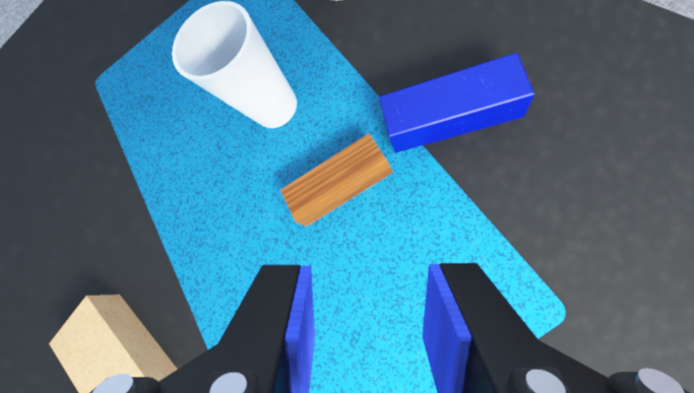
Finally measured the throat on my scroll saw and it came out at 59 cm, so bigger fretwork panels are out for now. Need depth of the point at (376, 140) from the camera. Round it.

It's roughly 30 cm from the lens.

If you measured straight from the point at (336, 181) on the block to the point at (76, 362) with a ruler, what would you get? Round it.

Approximately 27 cm.

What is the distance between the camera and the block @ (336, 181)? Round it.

Close to 28 cm.

